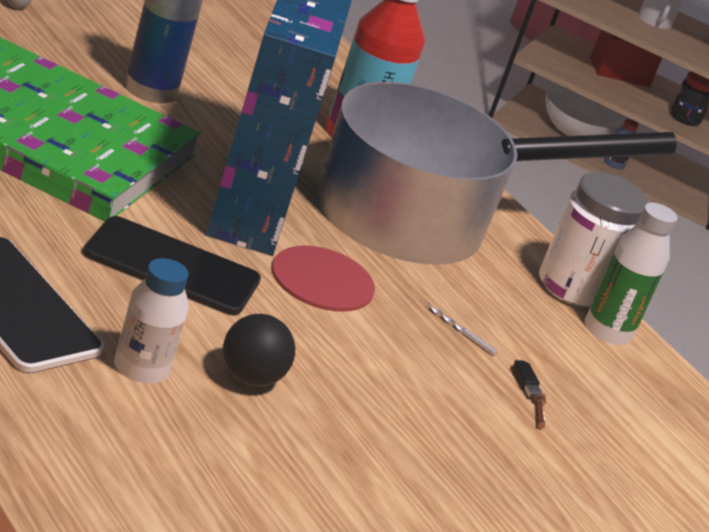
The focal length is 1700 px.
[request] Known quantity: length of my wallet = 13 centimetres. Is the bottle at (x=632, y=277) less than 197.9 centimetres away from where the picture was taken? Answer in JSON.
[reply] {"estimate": true}
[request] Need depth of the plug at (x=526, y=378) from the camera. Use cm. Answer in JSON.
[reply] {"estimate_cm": 143.3}
